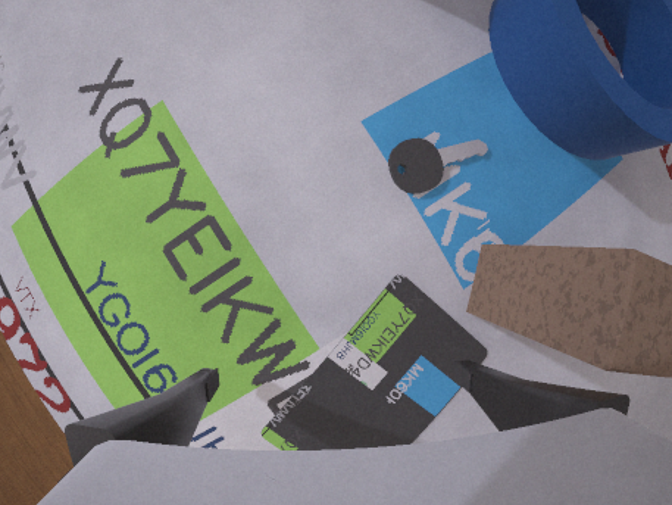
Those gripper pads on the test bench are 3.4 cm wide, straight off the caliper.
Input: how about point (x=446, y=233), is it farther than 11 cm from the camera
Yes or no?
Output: yes
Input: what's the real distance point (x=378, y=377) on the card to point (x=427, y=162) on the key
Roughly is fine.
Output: around 9 cm
